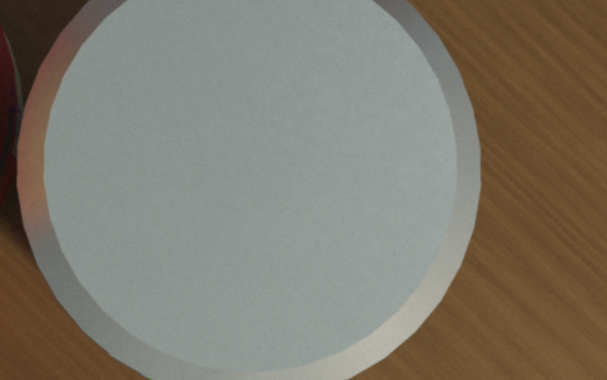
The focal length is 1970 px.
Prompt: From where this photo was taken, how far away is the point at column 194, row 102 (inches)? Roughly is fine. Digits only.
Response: 11

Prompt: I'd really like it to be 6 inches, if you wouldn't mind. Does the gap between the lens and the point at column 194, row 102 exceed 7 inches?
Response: yes

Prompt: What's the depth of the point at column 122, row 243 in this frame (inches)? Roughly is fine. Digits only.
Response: 11

